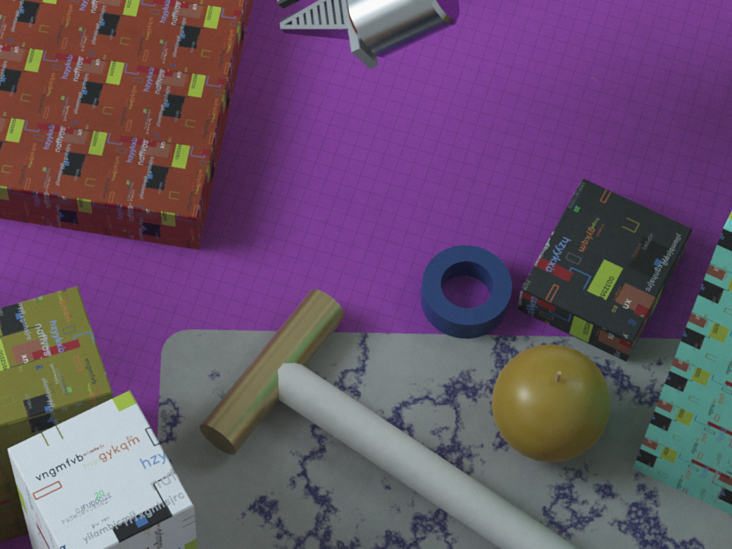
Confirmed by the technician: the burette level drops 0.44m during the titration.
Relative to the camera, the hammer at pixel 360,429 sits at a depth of 1.32m.
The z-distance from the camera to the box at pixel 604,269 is 1.37m.
